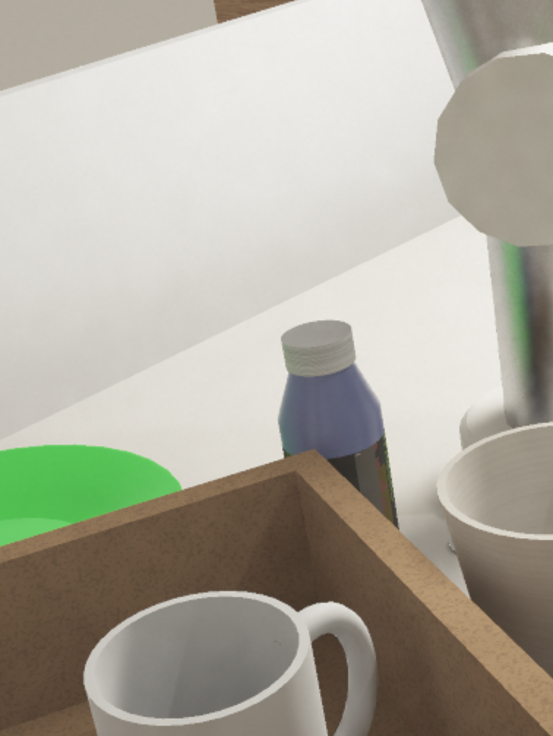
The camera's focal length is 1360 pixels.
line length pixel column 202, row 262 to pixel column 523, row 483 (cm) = 53.6
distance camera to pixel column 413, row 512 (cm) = 65.3
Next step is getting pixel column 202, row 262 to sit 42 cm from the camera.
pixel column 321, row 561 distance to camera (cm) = 54.9
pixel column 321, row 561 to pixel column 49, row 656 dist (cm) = 11.5
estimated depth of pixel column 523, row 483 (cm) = 52.3
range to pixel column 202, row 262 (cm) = 102.3
